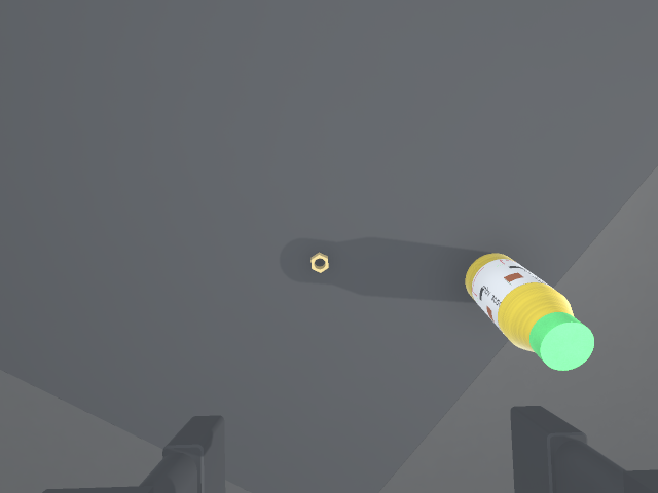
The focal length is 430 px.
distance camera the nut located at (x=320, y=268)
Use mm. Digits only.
329
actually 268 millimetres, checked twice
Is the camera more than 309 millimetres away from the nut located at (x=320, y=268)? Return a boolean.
False
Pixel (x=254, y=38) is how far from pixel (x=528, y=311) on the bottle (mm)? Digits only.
202
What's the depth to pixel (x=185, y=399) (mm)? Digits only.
297
